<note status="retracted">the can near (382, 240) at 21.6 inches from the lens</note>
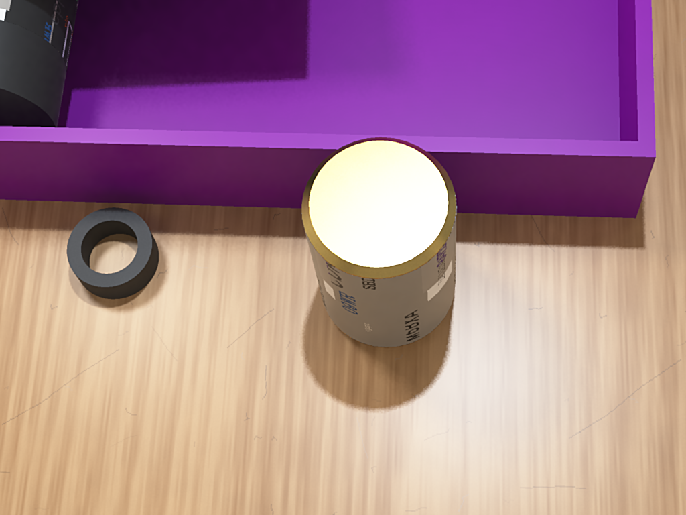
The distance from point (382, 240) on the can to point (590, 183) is 5.5 inches.
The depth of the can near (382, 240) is 24 inches.
